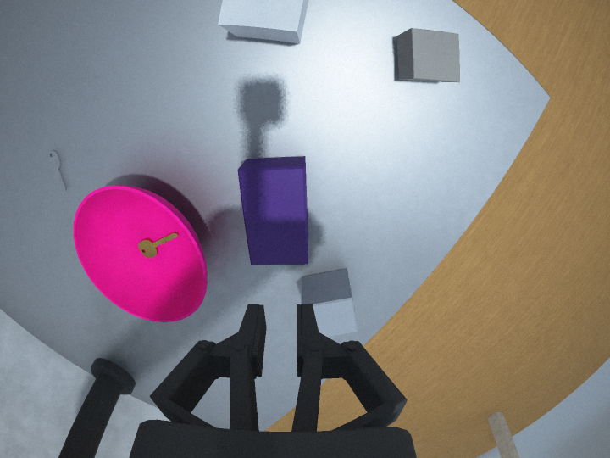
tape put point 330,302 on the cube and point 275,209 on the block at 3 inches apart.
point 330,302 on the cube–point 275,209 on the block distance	3 inches
